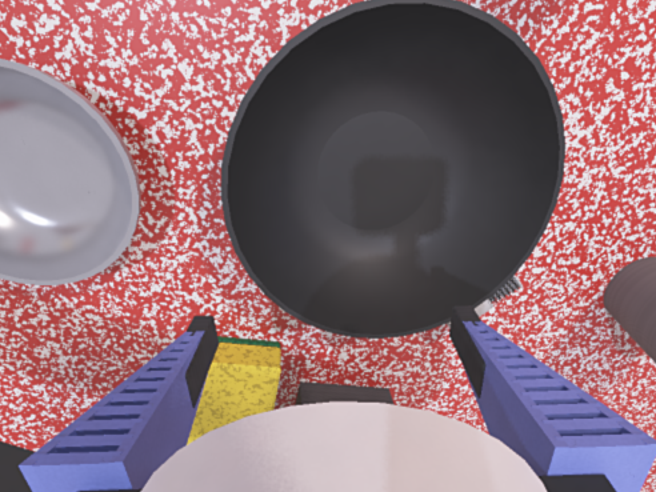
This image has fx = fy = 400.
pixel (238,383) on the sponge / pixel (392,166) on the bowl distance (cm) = 17.1
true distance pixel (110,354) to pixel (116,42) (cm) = 19.8
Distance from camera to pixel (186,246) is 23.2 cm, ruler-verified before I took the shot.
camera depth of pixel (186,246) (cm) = 23.2
